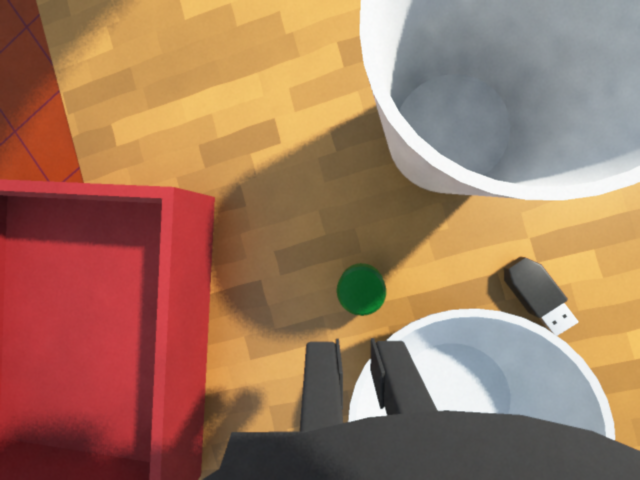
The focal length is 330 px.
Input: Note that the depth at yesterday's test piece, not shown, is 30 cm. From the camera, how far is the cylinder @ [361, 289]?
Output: about 15.3 cm
